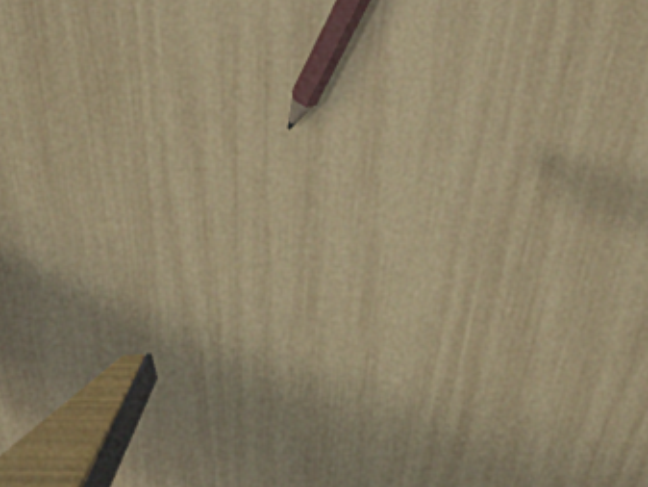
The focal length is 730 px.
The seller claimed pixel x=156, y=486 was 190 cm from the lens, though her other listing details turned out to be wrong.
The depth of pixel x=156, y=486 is 34.1 cm.
